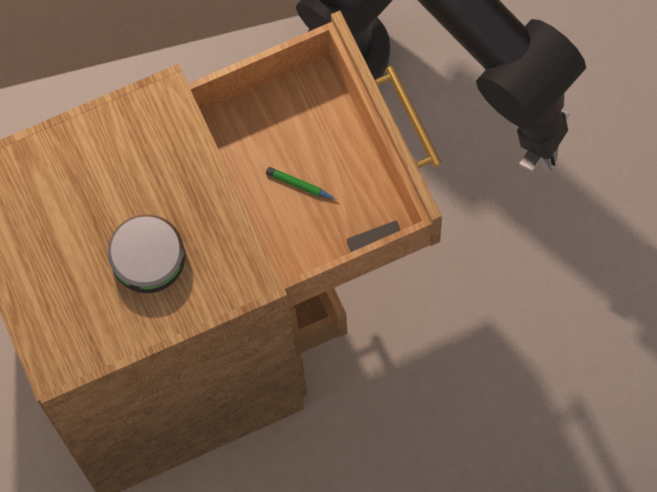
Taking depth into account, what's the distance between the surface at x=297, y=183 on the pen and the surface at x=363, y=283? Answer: ~48 centimetres
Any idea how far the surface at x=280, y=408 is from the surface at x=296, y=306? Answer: ~20 centimetres
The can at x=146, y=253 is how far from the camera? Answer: ~257 centimetres
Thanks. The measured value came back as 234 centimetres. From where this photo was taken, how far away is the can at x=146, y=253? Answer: 234 centimetres
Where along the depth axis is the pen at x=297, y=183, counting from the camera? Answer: ~249 centimetres
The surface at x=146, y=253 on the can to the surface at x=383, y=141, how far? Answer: ~29 centimetres
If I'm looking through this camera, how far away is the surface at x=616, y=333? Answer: ~288 centimetres
